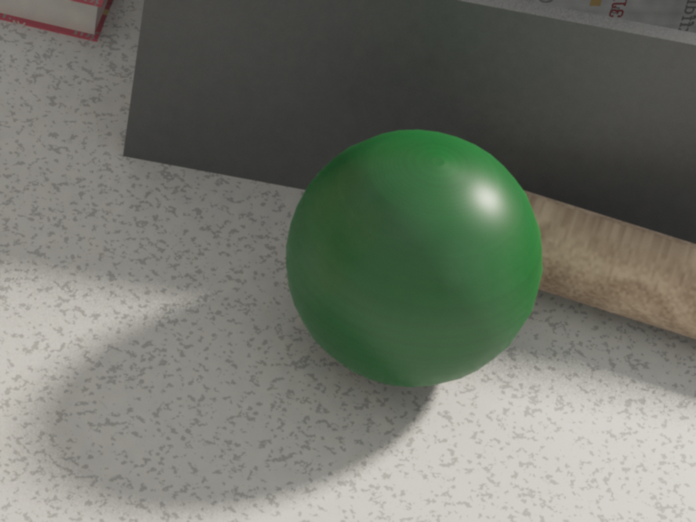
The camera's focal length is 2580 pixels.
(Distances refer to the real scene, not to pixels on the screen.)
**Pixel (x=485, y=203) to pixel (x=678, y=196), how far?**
9.8 centimeters

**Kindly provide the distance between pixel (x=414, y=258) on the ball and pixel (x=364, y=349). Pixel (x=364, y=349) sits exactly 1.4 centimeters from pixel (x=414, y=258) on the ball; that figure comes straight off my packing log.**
1.4 centimeters

